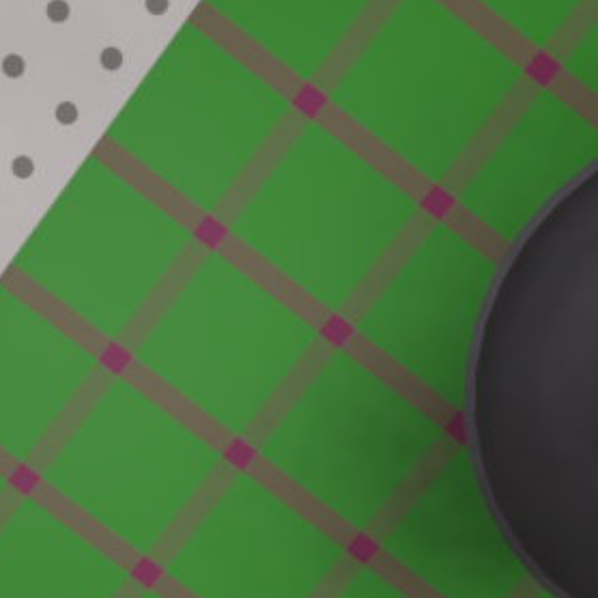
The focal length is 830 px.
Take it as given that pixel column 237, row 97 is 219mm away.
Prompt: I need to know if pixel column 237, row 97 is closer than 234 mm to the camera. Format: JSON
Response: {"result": true}

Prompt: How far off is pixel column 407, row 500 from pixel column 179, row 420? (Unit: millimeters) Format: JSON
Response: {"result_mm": 65}

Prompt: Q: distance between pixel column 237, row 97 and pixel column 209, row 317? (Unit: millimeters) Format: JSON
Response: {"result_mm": 57}

